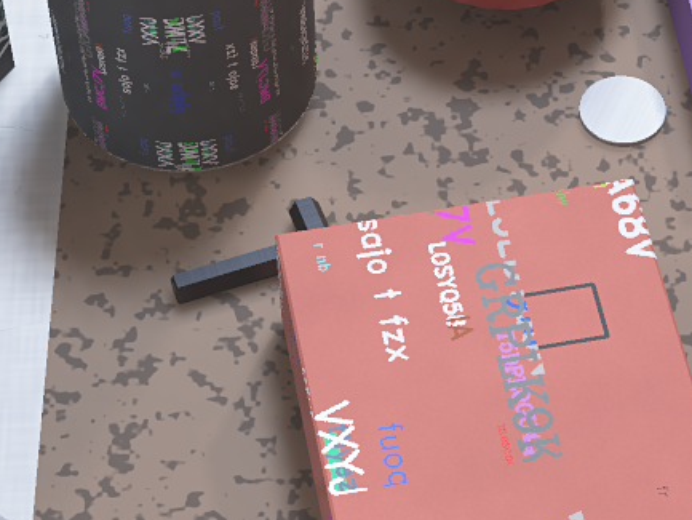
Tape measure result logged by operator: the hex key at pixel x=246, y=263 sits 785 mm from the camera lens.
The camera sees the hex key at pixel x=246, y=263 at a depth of 785 mm.
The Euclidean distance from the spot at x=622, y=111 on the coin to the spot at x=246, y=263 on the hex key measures 121 mm.
